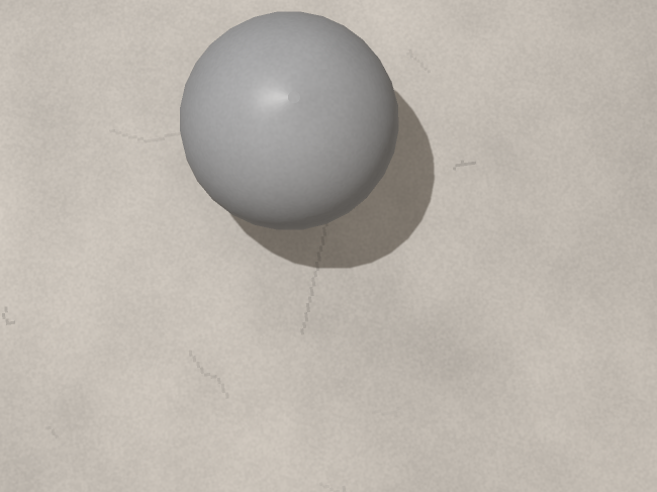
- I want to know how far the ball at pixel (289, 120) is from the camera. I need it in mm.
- ~236 mm
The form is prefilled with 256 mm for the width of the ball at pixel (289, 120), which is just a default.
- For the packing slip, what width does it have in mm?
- ~41 mm
